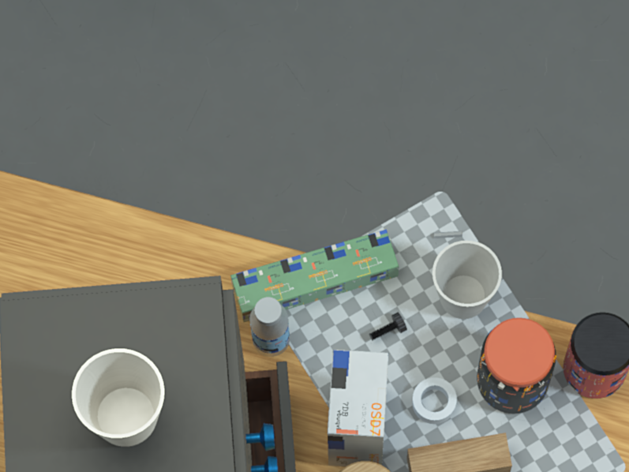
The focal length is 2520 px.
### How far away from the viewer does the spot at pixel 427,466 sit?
2.84 metres

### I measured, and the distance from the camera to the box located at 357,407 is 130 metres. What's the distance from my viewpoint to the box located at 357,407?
I think there's been a mix-up: it looks like 2.75 metres, not 130 metres.

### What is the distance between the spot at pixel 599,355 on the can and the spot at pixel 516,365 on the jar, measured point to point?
0.1 metres

